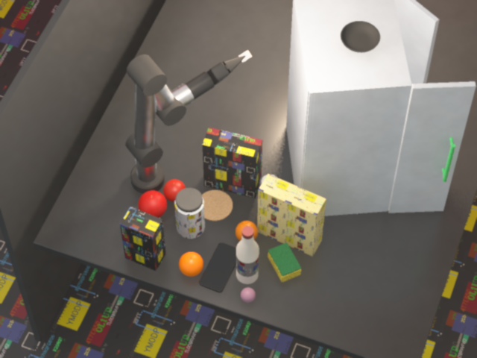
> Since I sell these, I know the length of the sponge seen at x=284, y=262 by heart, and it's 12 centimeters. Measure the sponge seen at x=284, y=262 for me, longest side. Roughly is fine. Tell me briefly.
The longest visible dimension of the sponge seen at x=284, y=262 is 12 centimeters.
